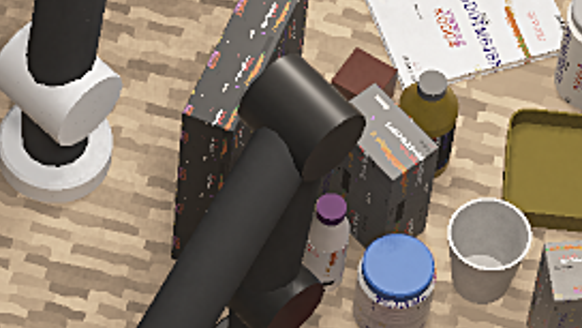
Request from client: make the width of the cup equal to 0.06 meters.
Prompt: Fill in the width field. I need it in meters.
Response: 0.08

